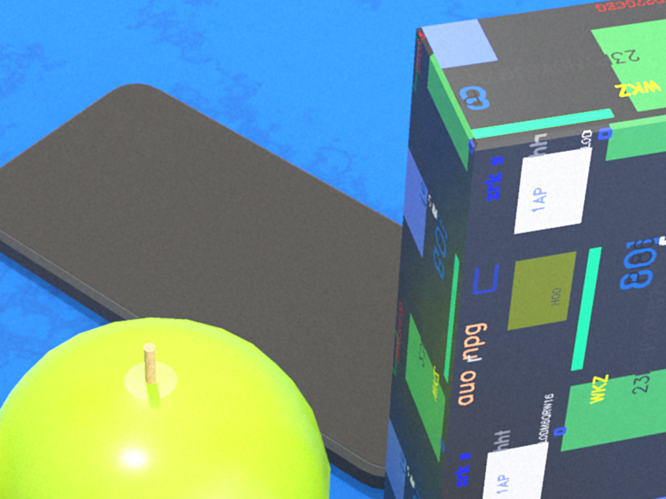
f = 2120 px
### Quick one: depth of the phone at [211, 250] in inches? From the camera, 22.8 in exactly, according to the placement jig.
22.8

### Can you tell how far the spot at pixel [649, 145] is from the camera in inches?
15.4

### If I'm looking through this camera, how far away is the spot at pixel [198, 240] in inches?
22.9

